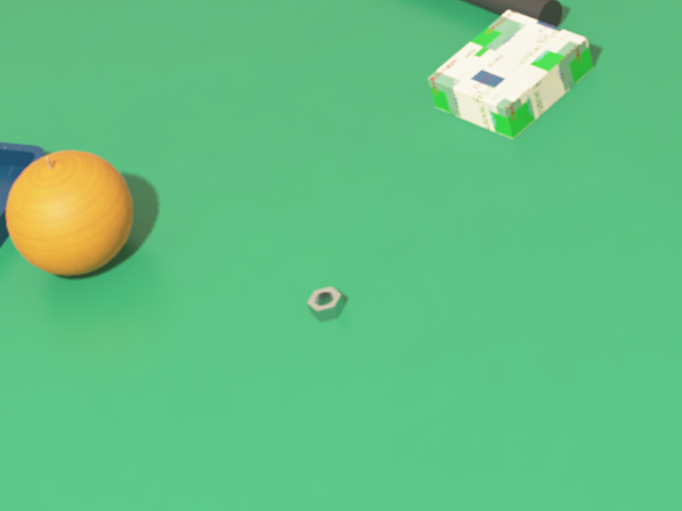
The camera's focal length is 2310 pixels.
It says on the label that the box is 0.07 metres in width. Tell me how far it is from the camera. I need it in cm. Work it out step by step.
True size = 7.0 cm (as stated)
Edges: (460, 117), (562, 29)
Size in the image = √((562 − 460)² + (117 − 29)²) = 135 px
Depth = focal length × true size ÷ size in the image = 2310 × 7.0 ÷ 135 = 119.8 cm
